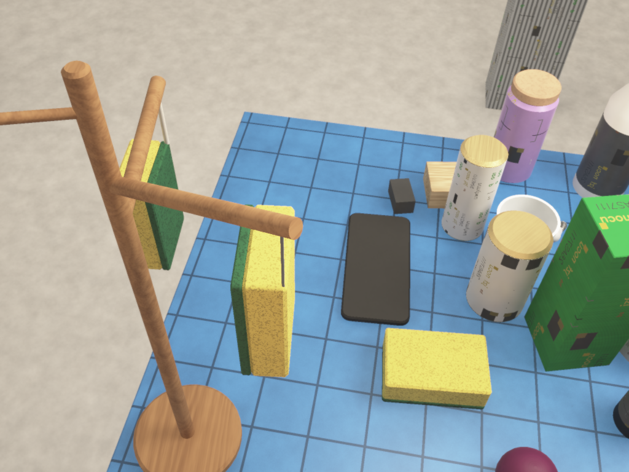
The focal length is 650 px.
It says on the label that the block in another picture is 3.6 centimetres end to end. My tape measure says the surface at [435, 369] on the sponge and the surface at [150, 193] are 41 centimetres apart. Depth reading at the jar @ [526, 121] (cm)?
80.1 centimetres

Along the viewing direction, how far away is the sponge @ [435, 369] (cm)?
66 centimetres

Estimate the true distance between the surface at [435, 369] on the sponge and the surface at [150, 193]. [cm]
41 centimetres

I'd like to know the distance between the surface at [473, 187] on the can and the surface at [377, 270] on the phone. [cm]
14.9 centimetres

